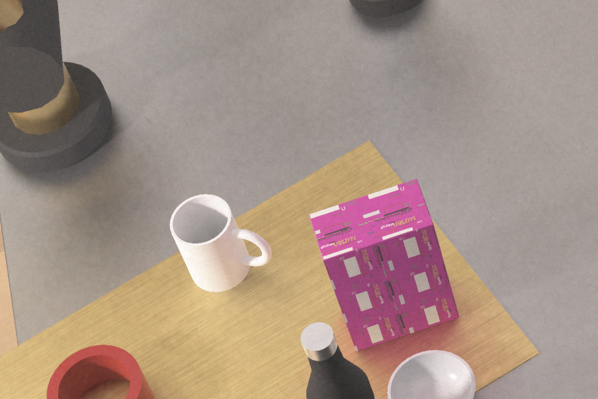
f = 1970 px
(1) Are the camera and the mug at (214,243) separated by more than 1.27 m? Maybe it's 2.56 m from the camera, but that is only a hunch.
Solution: Yes
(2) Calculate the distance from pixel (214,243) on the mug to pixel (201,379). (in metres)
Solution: 0.14
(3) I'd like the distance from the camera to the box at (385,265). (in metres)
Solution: 1.91
